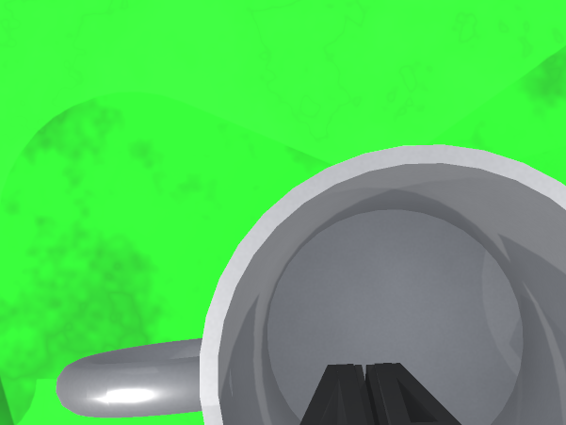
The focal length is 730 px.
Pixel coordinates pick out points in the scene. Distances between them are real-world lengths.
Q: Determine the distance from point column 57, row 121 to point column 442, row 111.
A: Approximately 11 centimetres.
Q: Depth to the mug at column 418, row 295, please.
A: Approximately 19.4 centimetres.
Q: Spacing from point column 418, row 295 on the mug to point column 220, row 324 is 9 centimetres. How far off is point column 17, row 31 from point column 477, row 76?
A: Approximately 13.4 centimetres.
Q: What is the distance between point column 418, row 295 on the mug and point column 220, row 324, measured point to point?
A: 9 centimetres.
